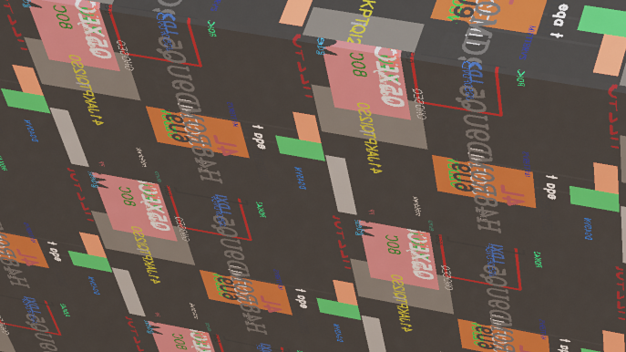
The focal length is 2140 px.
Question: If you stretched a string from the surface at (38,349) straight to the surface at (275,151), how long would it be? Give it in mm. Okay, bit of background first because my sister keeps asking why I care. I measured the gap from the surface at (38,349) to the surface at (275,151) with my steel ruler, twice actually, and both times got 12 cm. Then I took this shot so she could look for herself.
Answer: 120

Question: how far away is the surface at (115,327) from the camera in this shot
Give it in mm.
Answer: 469

